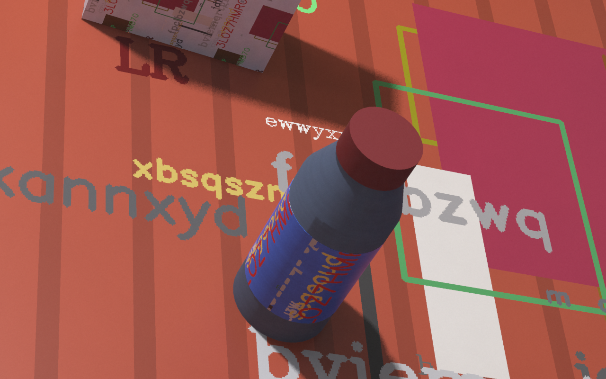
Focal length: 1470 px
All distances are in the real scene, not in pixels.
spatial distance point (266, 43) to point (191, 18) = 3.8 cm.
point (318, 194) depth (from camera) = 55.6 cm.
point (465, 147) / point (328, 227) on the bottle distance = 18.9 cm.
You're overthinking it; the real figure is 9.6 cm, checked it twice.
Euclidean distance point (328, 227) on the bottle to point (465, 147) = 9.6 cm.
